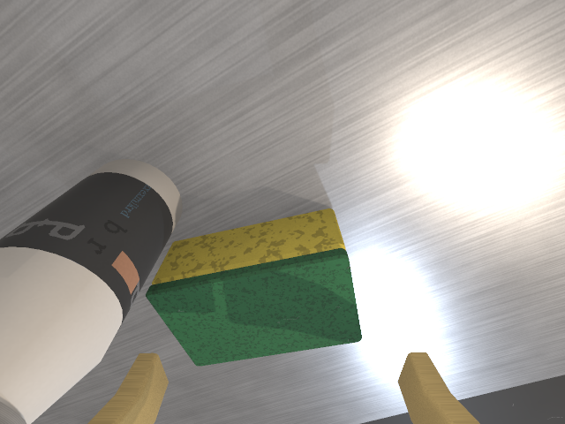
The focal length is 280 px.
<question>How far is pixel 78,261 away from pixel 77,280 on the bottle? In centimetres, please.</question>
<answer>0.6</answer>
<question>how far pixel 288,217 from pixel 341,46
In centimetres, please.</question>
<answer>7.6</answer>
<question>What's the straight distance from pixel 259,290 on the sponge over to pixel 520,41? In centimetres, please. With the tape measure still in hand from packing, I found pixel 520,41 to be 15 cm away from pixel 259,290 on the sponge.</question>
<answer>15</answer>
